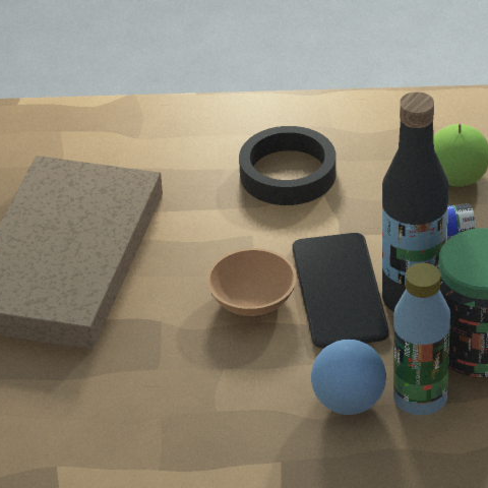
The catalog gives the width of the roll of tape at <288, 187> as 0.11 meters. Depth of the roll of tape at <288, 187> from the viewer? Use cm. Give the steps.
Real span = 11.0 cm (from the question)
Edge pixels: (239, 165), (336, 165)
Apparent span = 336 − 239 = 97 px
Focal length ≈ 2020 px
Distance from the camera = focal length × real span ÷ apparent span = 2020 × 11.0 ÷ 97 = 229.1 cm
